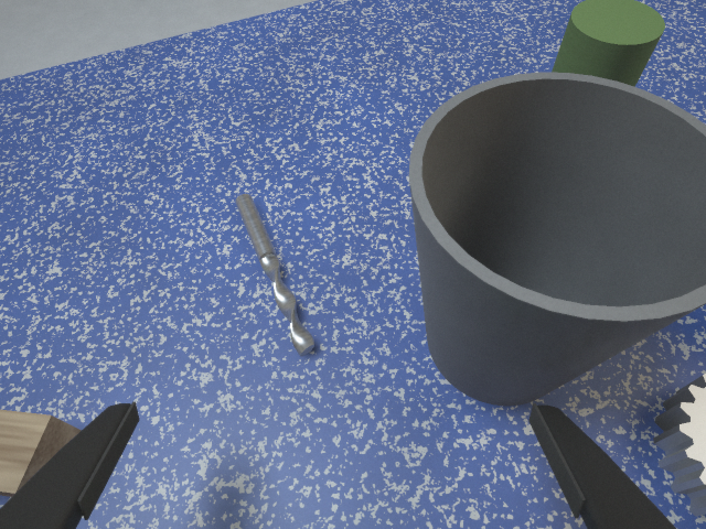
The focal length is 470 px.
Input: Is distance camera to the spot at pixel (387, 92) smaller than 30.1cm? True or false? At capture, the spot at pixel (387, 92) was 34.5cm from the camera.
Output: false
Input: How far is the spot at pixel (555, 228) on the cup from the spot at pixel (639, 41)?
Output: 11.6cm
